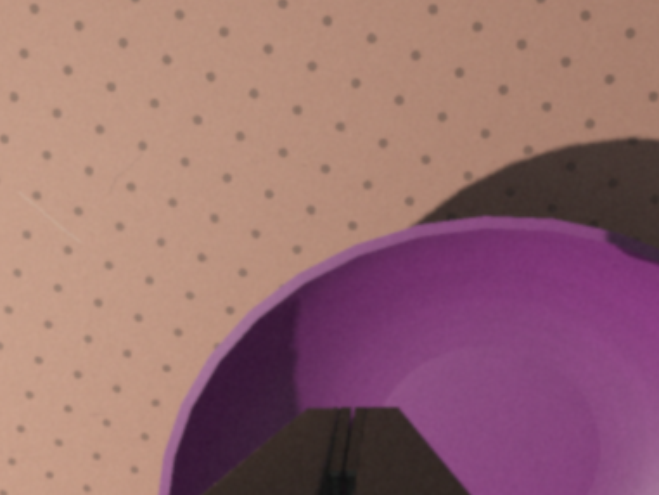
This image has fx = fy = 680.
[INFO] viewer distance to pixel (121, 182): 23.9 cm
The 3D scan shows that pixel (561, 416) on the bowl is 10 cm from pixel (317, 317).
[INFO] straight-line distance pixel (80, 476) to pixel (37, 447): 2.1 cm
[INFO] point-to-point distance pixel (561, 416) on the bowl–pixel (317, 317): 10 cm
